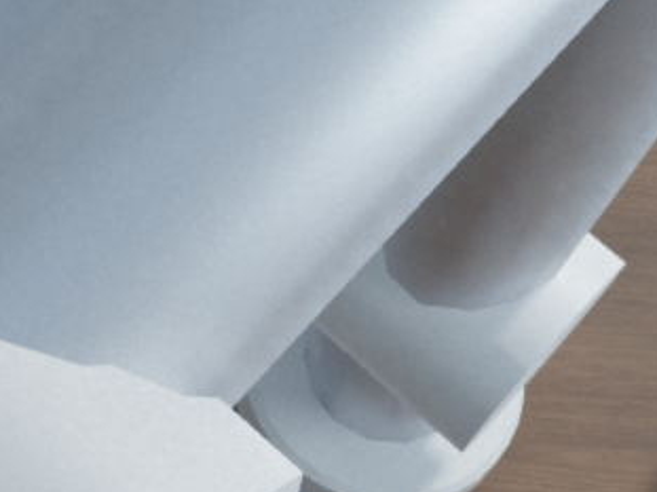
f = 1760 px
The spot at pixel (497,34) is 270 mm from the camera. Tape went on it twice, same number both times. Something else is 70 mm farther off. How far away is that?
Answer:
Going by the figure you gave, it's 340 mm.
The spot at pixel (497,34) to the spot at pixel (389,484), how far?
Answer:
In the real scene, the spot at pixel (497,34) and the spot at pixel (389,484) are separated by 564 mm, point to point.
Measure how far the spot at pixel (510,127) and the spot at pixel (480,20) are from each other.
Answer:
The Euclidean distance from the spot at pixel (510,127) to the spot at pixel (480,20) measures 334 mm.
